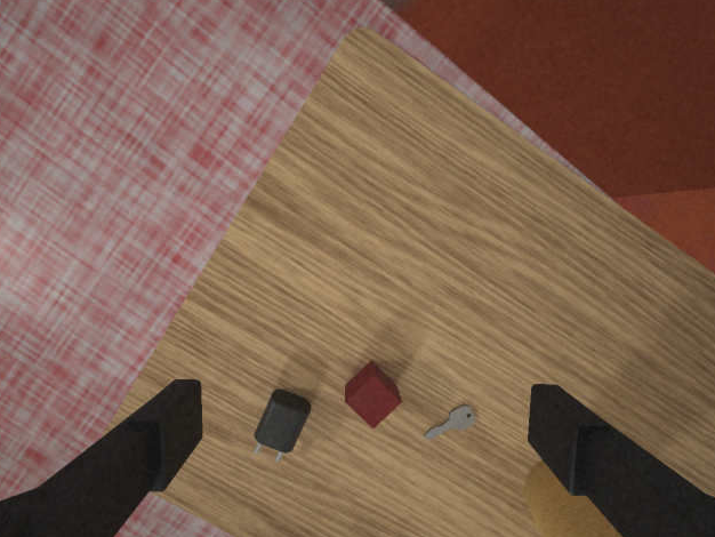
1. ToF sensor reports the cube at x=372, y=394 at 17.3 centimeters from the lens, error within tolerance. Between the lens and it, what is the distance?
17.3 centimeters
